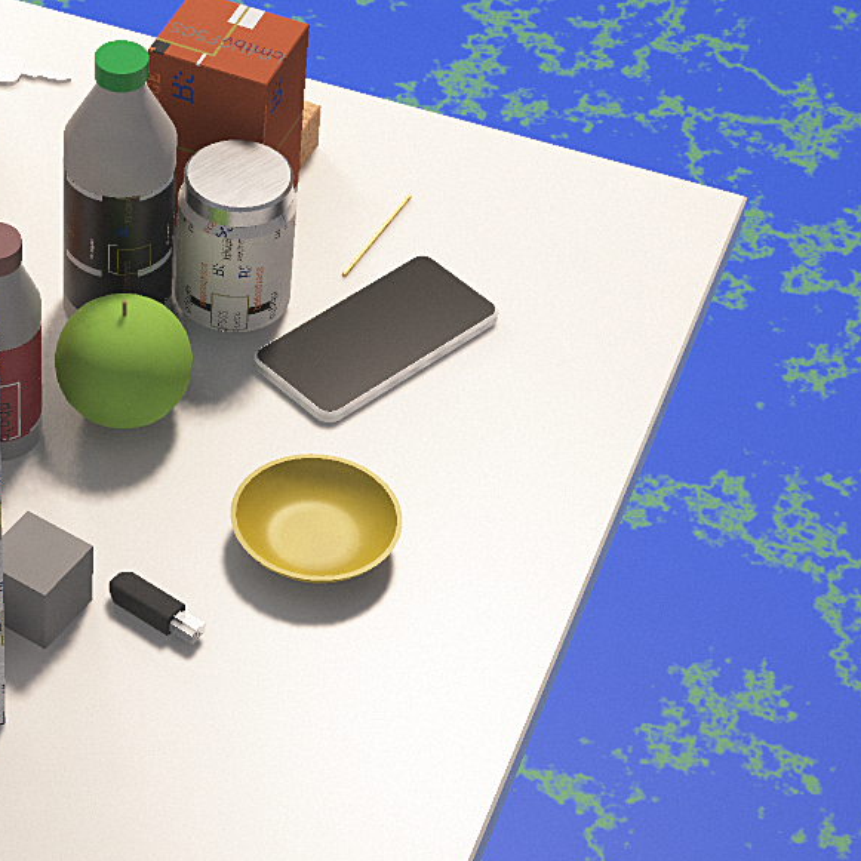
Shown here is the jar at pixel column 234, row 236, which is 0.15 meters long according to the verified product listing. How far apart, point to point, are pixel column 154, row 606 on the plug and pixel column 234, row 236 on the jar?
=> 0.32 meters
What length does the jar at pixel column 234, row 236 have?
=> 0.15 meters
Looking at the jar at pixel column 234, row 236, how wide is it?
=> 0.09 meters
